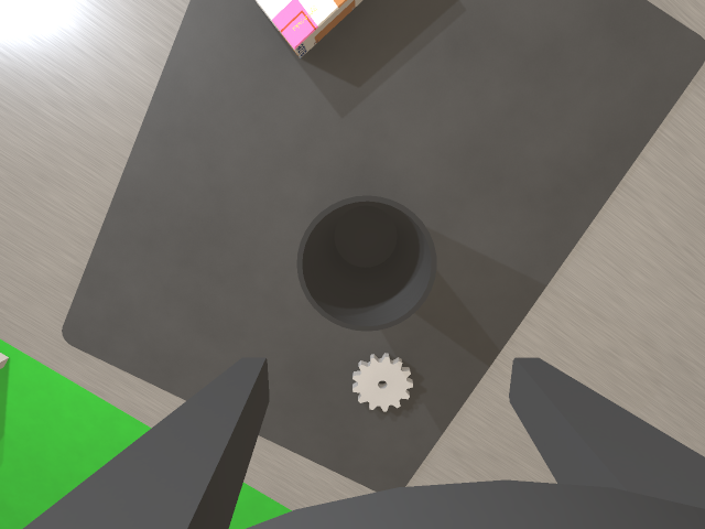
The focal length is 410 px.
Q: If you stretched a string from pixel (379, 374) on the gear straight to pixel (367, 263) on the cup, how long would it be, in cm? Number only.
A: 9.3
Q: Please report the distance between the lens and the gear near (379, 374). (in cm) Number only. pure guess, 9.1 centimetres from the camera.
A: 33.3
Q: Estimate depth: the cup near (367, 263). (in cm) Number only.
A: 31.4
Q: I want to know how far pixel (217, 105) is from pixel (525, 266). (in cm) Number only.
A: 26
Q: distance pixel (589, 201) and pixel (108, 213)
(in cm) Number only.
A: 36.5
